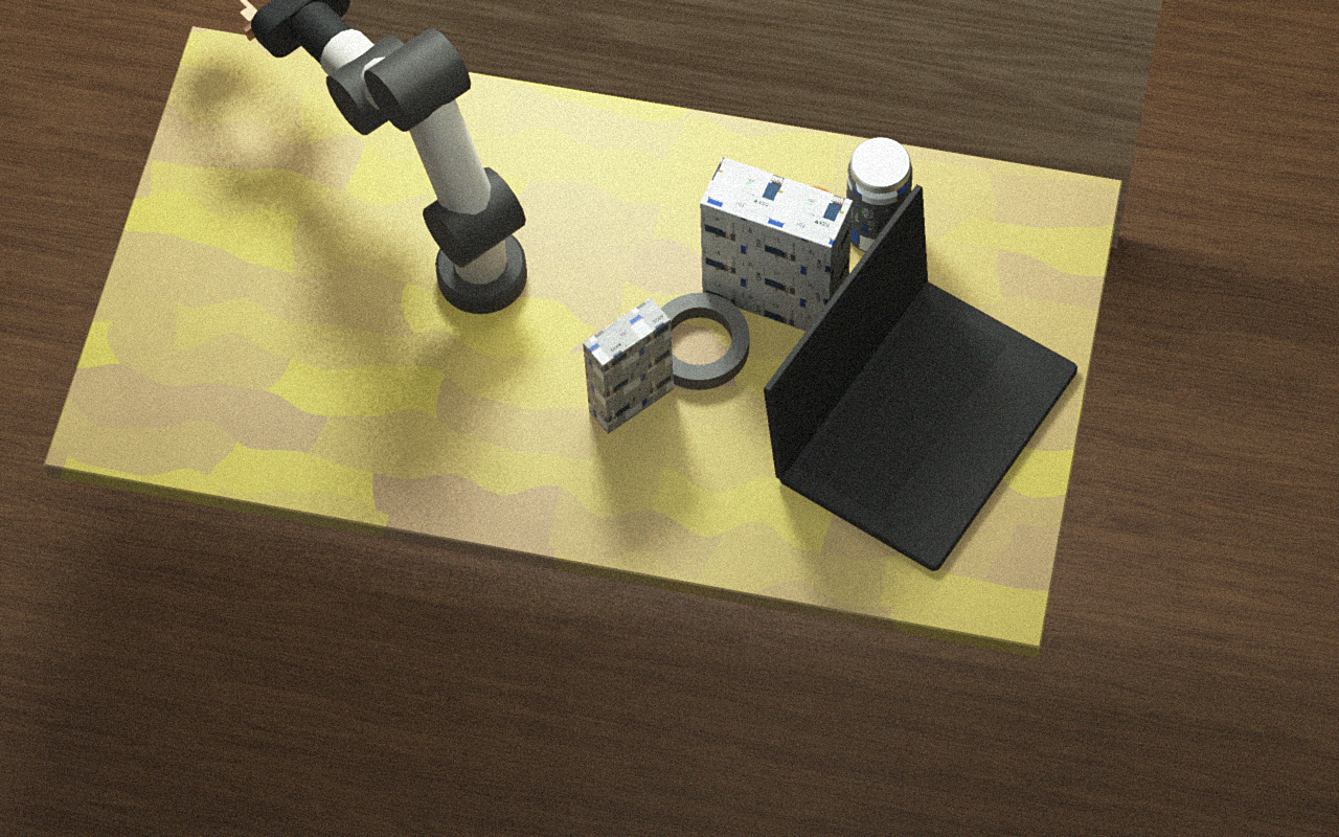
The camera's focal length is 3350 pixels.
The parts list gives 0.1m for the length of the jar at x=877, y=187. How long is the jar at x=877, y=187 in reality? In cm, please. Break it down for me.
Physical size ≈ 10.0 cm (your figure)
So the length is 10.0 cm.
